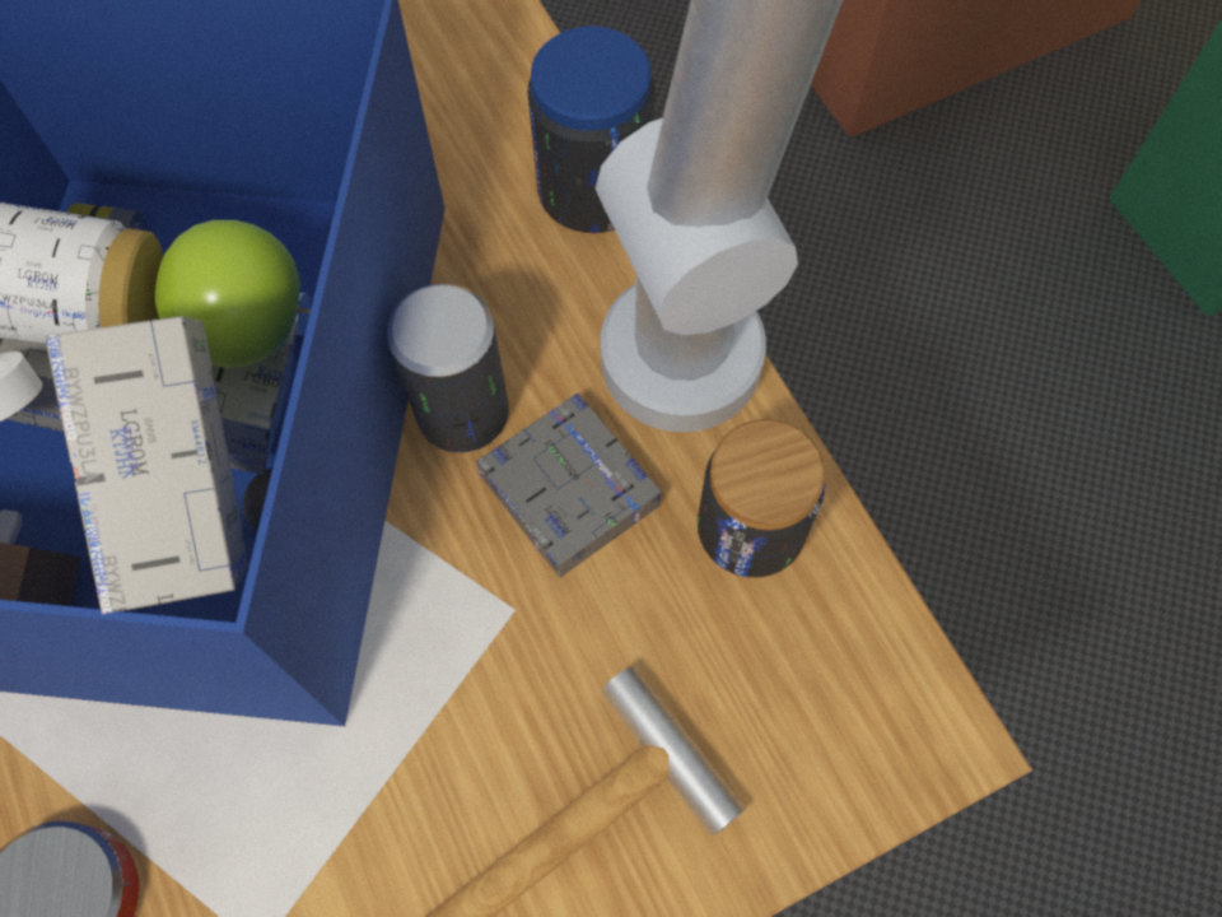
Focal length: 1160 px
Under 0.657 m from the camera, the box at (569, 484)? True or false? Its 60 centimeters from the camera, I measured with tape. true
